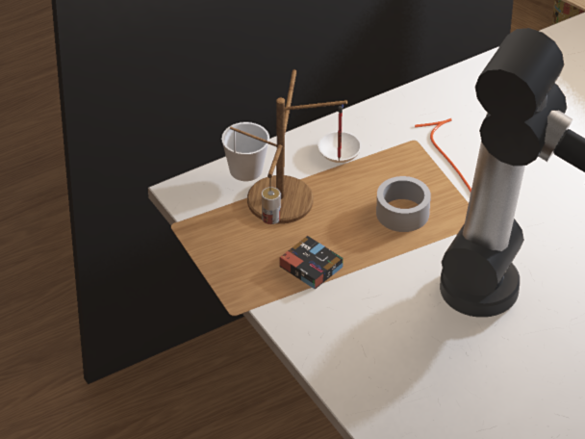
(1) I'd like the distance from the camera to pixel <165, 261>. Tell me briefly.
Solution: 488cm, roughly.
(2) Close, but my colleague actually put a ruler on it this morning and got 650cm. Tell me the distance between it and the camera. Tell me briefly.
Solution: 650cm from the camera.
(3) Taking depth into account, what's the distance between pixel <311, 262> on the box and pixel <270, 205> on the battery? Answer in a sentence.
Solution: I get 18cm.
